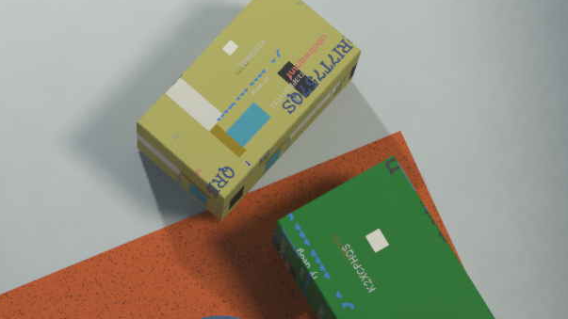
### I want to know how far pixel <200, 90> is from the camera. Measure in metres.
Roughly 1.33 m

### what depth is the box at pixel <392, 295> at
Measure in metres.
Roughly 1.31 m

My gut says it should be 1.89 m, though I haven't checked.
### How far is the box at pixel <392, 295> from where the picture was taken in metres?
Roughly 1.31 m

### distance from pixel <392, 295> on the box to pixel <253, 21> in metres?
Roughly 0.2 m

